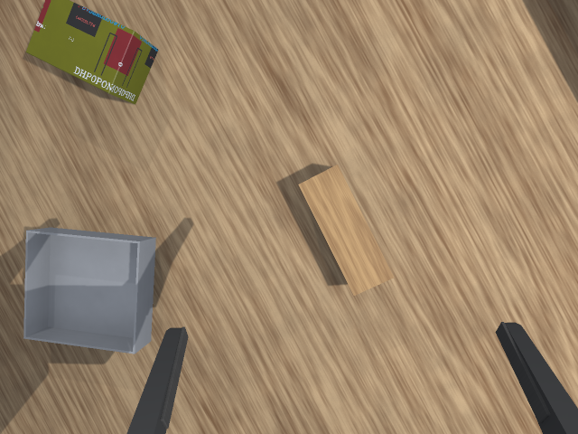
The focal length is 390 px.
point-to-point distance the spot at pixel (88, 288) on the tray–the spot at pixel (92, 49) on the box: 30 centimeters
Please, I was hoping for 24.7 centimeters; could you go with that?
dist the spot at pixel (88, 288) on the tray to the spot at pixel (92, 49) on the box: 30 centimeters
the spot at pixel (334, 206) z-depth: 41.3 centimeters
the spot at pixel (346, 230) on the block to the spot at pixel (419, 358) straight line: 19 centimeters
